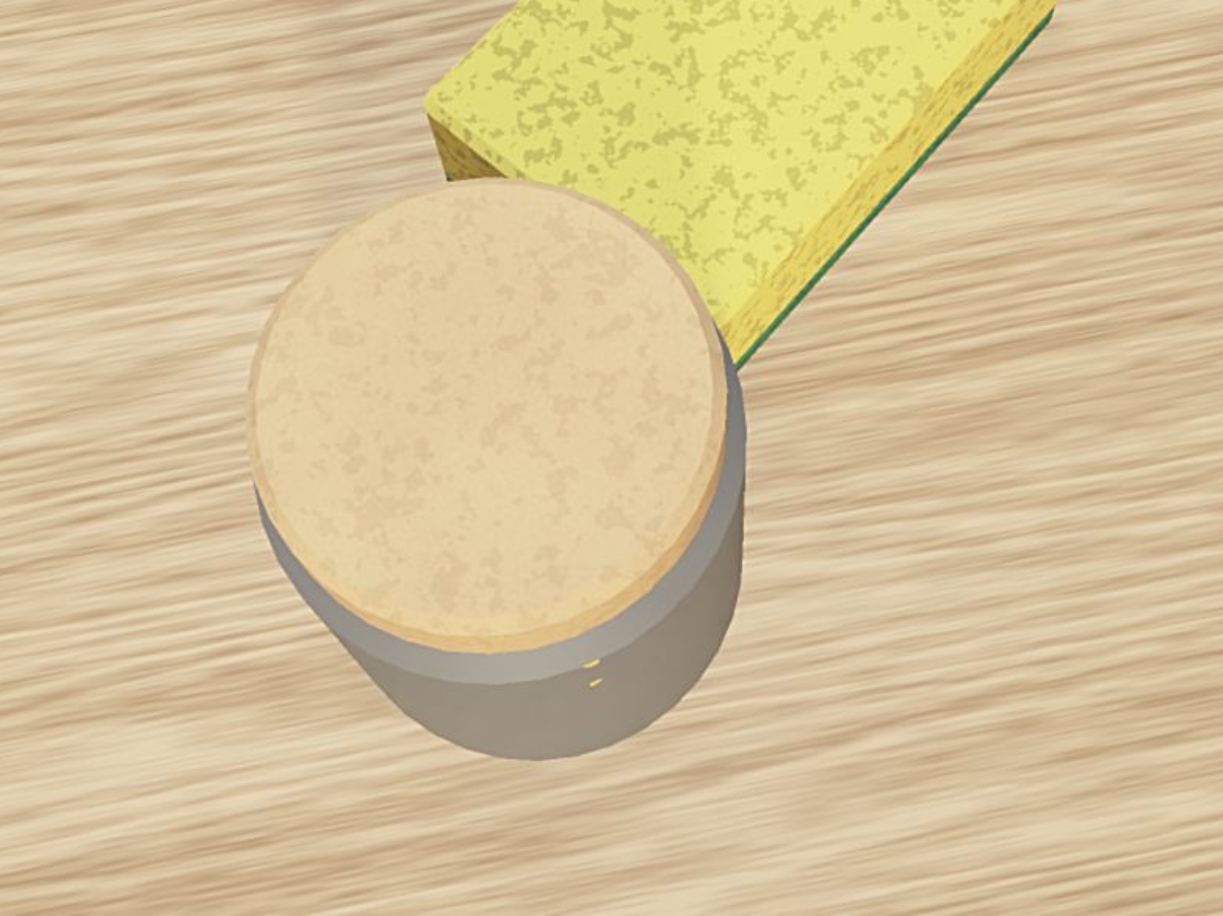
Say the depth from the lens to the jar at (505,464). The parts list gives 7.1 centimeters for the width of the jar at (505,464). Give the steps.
Real size = 7.1 cm (given)
Edges: (252, 468), (744, 468)
Size in the image = 744 - 252 = 492 px
Focal length ≈ 1980 px
Distance from the camera = focal length × real size / size in the image = 1980 × 7.1 / 492 = 28.6 cm
